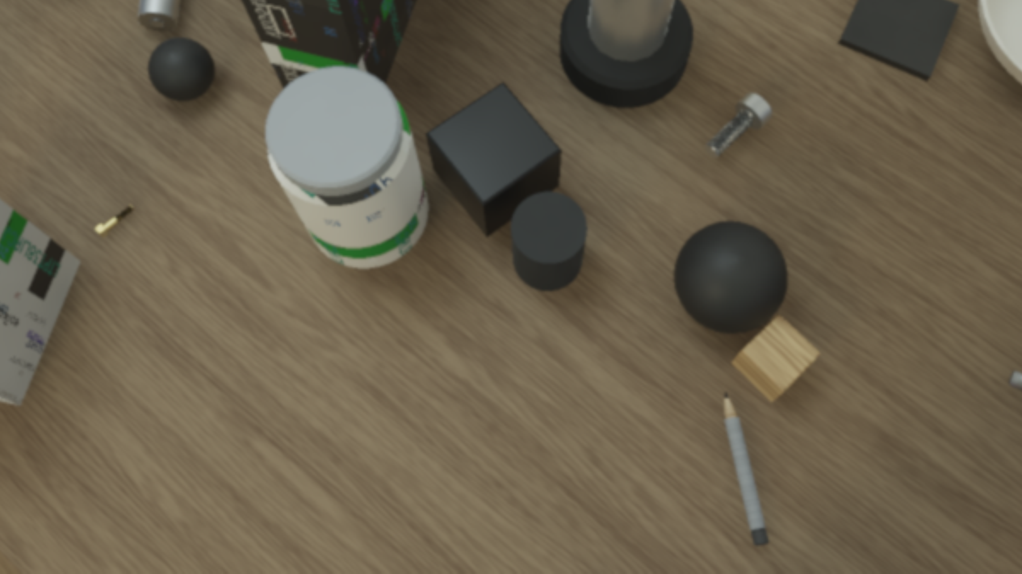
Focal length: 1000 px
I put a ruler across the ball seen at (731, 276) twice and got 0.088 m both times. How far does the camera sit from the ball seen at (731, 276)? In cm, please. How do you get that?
Physical span ≈ 8.8 cm (given)
Endpoints: (673, 277), (787, 277)
Span in pixels = 787 − 673 = 114 px
Depth = focal length × physical span ÷ span in pixels = 1000 × 8.8 ÷ 114 = 77.2 cm
